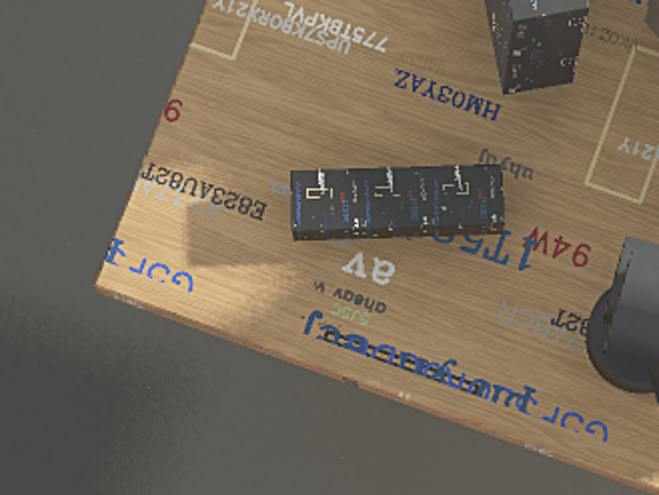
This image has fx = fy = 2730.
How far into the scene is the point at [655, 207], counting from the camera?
225 cm
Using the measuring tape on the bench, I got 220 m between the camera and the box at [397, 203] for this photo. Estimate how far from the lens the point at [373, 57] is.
229 cm
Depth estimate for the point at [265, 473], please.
296 cm
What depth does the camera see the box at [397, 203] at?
It looks closer to 222 cm, so I'd double-check that 220 m.
